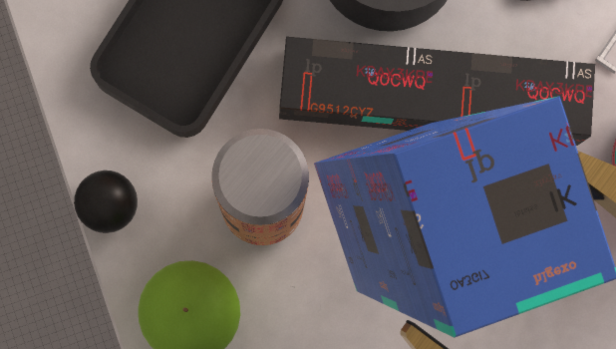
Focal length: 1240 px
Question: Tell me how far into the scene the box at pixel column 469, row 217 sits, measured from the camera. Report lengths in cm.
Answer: 46.5 cm

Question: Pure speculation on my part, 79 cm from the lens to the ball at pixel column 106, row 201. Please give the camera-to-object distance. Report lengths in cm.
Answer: 76.2 cm

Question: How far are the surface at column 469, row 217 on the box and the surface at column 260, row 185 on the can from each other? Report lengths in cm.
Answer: 22.3 cm

